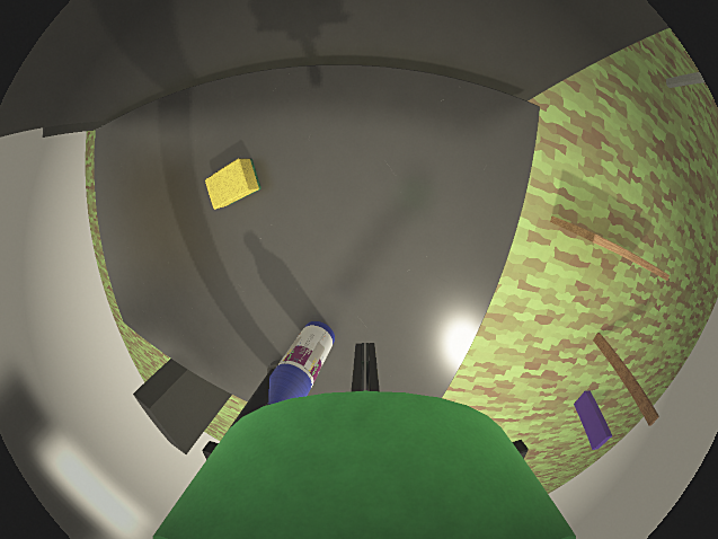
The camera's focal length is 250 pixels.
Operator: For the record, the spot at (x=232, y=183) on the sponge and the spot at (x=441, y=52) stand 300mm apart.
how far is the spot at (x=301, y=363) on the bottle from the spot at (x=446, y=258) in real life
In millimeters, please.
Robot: 218
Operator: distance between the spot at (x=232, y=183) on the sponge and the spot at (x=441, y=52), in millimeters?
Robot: 300
